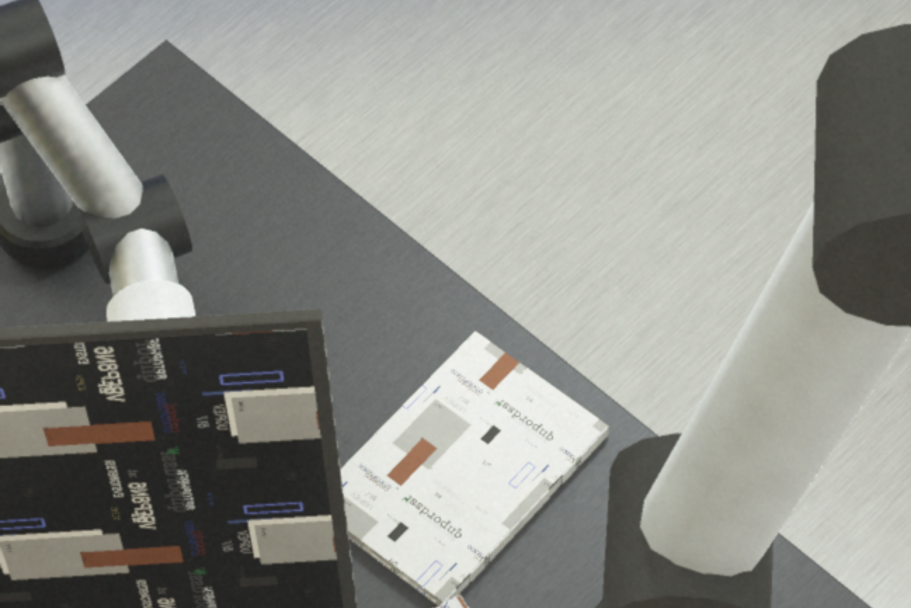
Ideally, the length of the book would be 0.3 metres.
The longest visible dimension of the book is 0.2 metres.
